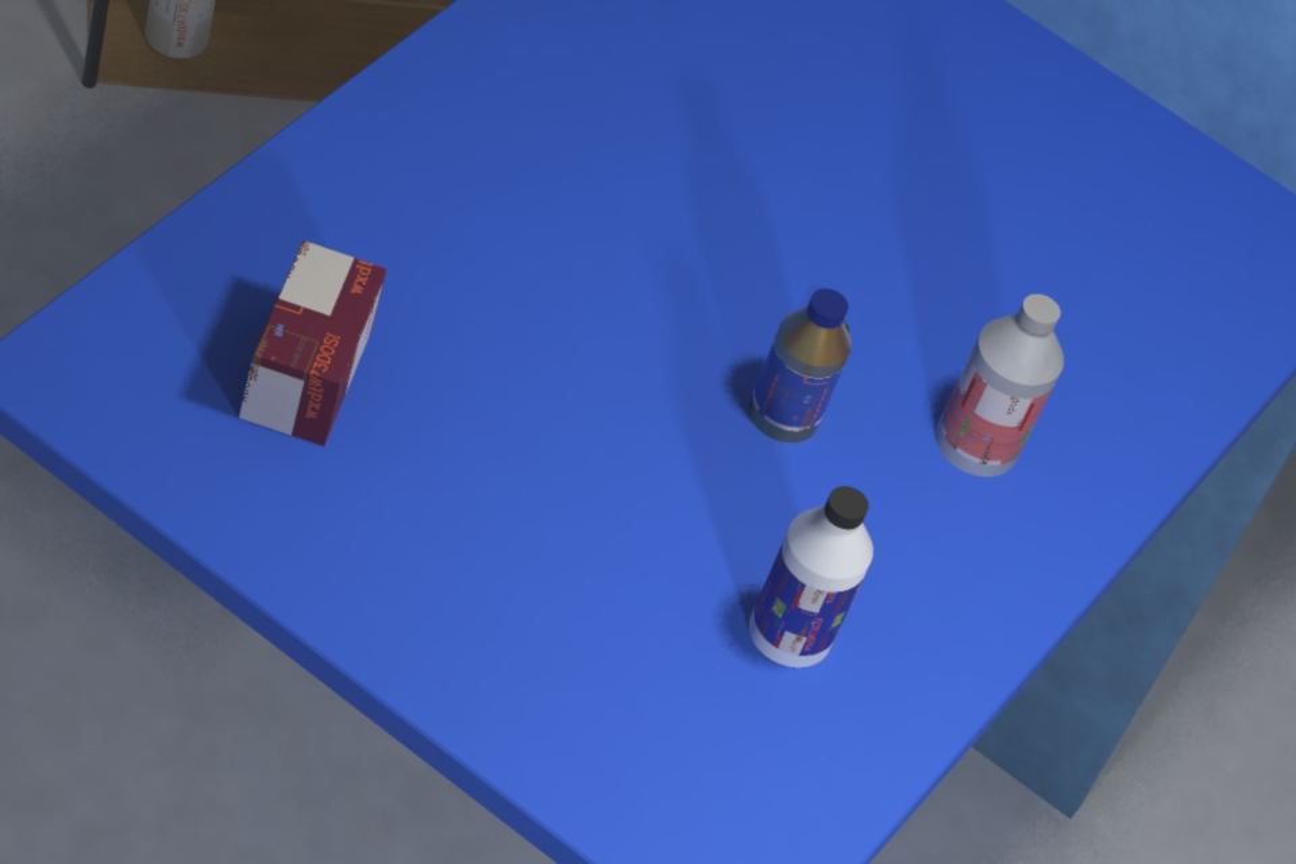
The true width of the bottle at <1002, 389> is 0.07 m.
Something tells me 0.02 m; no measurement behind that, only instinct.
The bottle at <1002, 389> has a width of 0.07 m.
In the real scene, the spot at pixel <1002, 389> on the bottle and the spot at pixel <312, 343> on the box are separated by 0.54 m, point to point.
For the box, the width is 0.07 m.
